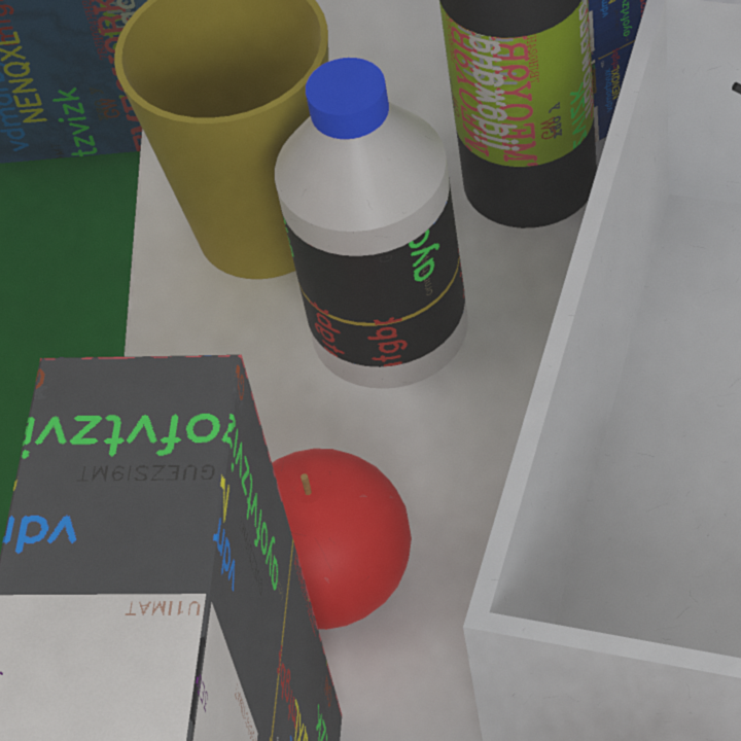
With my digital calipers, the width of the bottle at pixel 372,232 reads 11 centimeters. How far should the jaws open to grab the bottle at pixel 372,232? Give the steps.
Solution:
Actual span ≈ 11.0 cm, as given
So the width is 11.0 cm.
